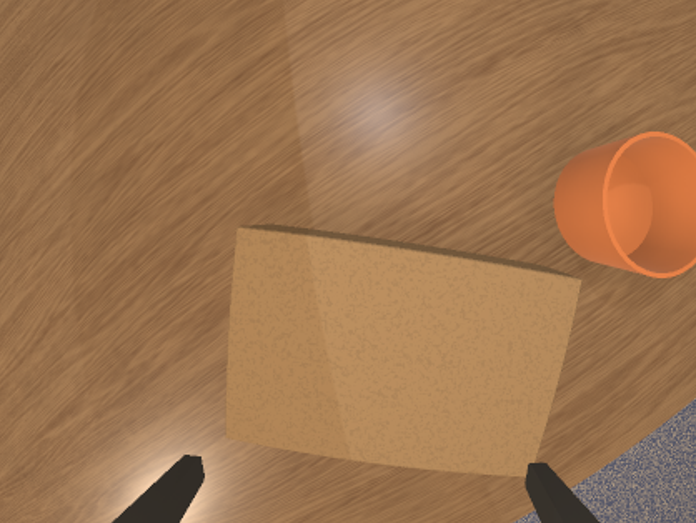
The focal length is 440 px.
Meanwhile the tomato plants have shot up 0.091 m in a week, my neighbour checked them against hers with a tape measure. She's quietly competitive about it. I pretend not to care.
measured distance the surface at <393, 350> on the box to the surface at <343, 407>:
0.046 m.
